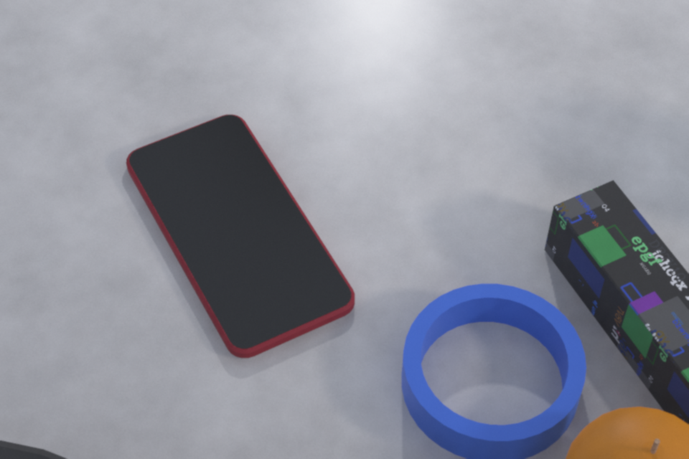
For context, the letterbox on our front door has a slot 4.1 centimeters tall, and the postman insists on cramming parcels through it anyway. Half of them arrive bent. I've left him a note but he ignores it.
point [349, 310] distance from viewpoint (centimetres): 75.2
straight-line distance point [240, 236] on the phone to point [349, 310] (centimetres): 7.7
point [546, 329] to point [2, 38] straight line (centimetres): 39.5
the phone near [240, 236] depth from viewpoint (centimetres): 77.5
